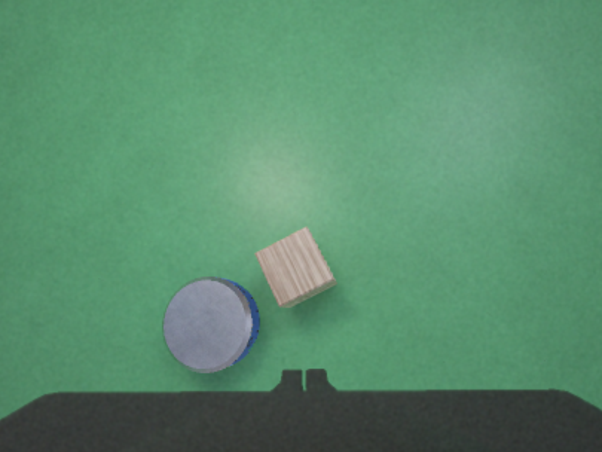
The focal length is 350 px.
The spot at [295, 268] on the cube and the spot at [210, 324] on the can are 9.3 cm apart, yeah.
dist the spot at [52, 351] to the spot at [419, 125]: 44.4 cm.
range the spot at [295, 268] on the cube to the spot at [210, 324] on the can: 9.3 cm.
